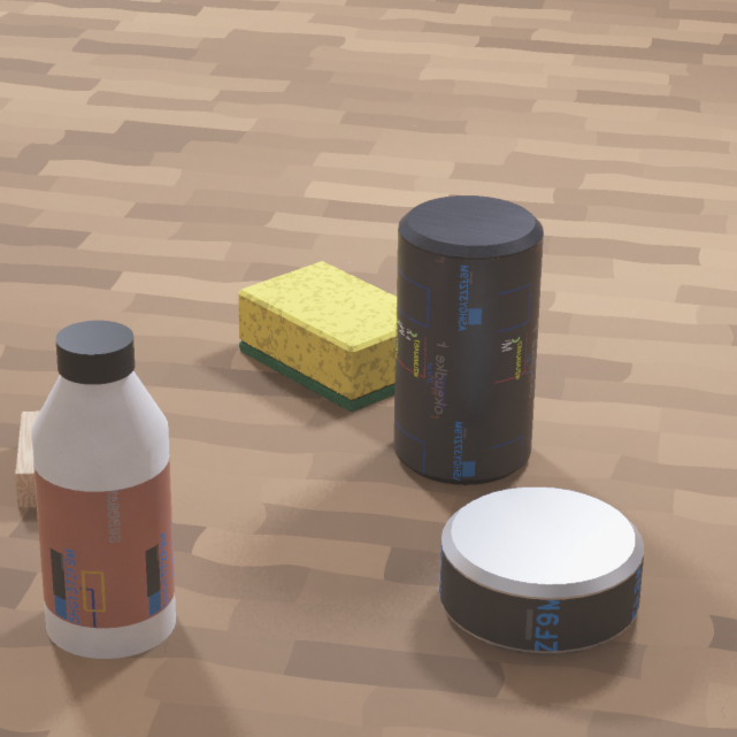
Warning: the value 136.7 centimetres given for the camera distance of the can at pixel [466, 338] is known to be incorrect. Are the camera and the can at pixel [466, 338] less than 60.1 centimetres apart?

Nope.

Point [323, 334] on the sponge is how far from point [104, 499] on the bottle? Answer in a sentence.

I'd say 24.7 centimetres.

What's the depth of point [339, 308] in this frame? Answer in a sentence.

Its depth is about 105.6 centimetres.

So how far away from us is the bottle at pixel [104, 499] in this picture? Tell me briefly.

Approximately 80.8 centimetres.

